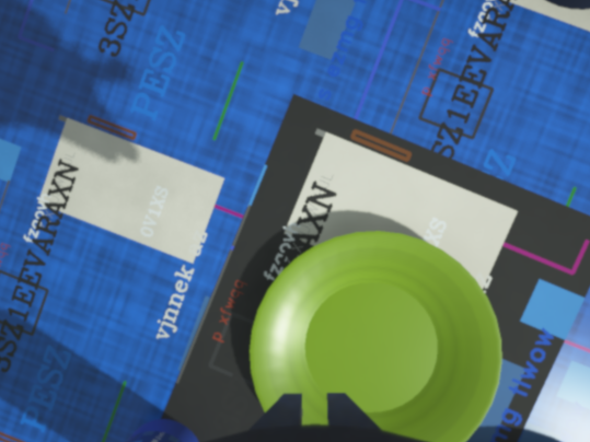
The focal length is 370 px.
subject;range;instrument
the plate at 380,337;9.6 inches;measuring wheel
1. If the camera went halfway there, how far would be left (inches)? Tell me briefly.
It works out to 4.8 inches.
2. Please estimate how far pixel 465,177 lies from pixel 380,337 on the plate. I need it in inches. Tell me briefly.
4.7 inches
